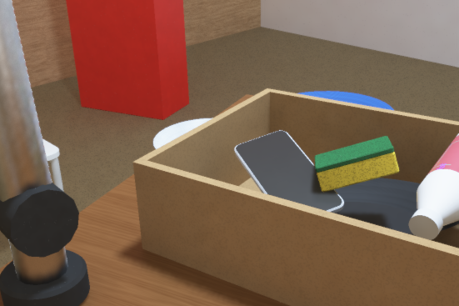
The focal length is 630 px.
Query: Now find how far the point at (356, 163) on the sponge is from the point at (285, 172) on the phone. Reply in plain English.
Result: The point at (285, 172) on the phone and the point at (356, 163) on the sponge are 9 cm apart.
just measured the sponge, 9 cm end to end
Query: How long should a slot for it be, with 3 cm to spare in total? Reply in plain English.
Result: It works out to 12 cm.
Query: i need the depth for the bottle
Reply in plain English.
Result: The range from the camera to the bottle is 68 cm.
